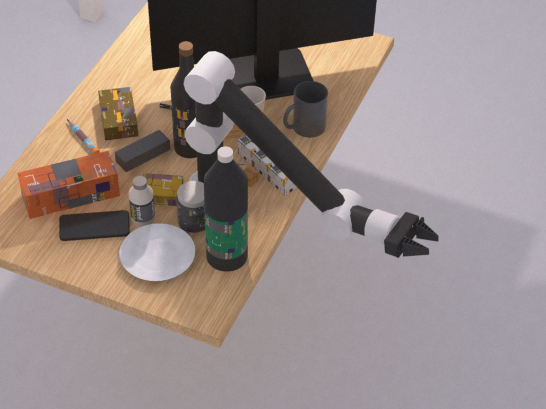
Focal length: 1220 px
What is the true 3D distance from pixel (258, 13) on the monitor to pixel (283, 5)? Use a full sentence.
Measured in 3D, the distance from pixel (258, 13) on the monitor to pixel (283, 5) is 0.07 meters.
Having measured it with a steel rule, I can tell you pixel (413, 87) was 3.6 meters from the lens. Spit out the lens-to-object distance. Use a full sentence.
Relative to the camera, pixel (413, 87) sits at a depth of 3.6 meters.
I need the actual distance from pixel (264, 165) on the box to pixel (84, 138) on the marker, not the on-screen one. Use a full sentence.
The distance from pixel (264, 165) on the box to pixel (84, 138) on the marker is 0.39 meters.
